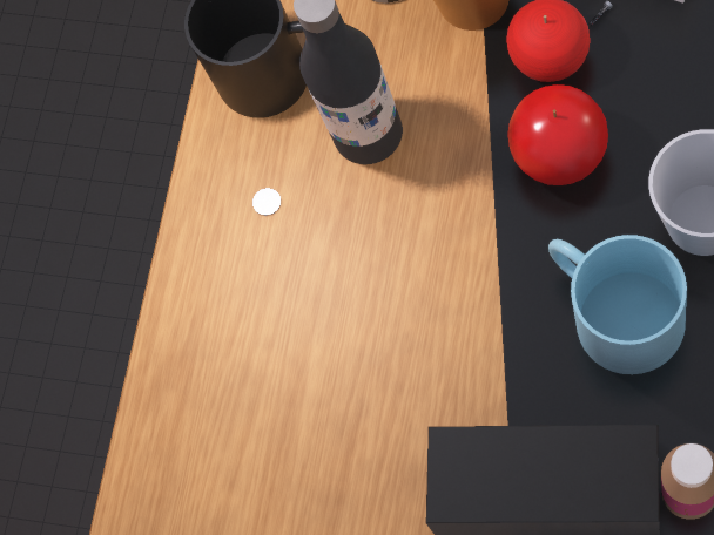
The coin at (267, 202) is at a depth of 144cm.
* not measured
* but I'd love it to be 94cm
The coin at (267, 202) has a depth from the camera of 144cm.
